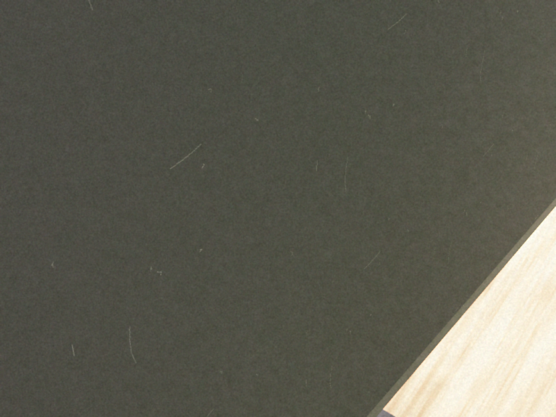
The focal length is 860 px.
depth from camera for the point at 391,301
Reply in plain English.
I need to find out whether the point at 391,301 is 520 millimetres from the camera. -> The camera is 359 millimetres from the point at 391,301.
